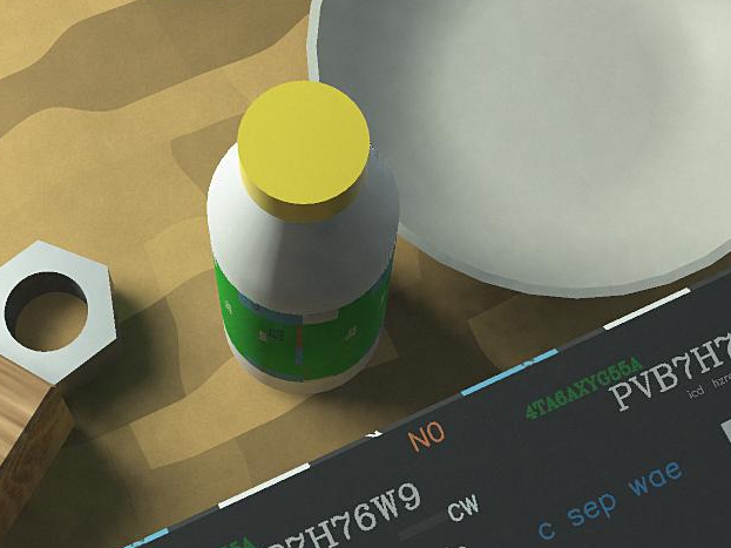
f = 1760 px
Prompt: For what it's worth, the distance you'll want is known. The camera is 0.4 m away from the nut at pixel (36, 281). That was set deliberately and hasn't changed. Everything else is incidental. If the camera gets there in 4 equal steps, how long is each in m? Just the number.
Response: 0.1

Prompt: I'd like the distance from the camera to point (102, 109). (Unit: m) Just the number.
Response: 0.42

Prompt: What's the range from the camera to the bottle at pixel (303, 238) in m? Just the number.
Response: 0.32

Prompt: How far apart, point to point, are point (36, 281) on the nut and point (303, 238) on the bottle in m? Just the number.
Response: 0.1

